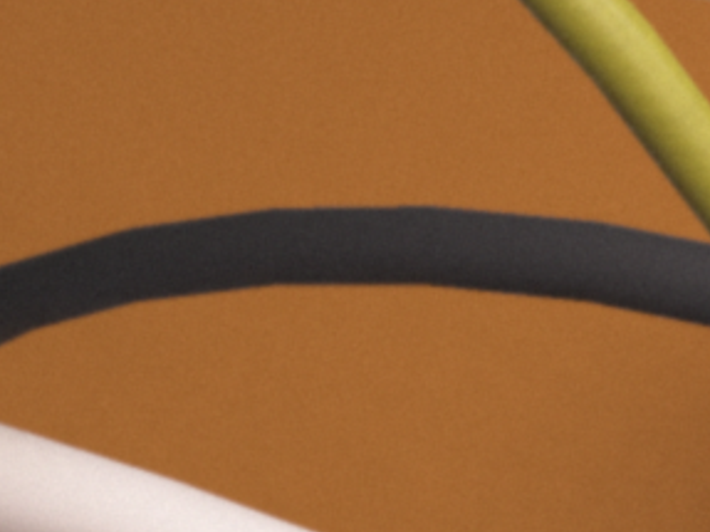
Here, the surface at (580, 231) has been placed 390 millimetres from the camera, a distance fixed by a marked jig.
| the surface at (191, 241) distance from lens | 416 millimetres |
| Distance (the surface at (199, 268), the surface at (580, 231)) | 48 millimetres |
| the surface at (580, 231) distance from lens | 390 millimetres |
